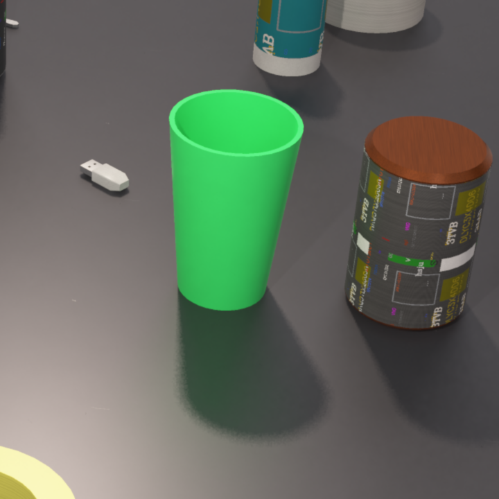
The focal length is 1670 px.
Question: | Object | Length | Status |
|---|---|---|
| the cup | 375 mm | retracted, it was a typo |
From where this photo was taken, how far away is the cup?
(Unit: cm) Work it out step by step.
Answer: Actual size ≈ 13.0 cm
Edge pixels: (234, 90), (245, 307)
Size in the image = sqrt((245 - 234)^2 + (307 - 90)^2) = 217 px
Depth = focal length * actual size / size in the image = 1670 * 13.0 / 217 = 100.0 cm
